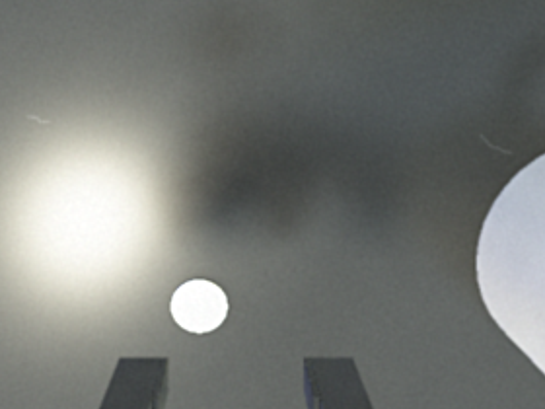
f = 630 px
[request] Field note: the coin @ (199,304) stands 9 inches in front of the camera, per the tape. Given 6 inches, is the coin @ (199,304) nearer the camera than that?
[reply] No
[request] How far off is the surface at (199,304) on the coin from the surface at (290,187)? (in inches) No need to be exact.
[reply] 2 inches
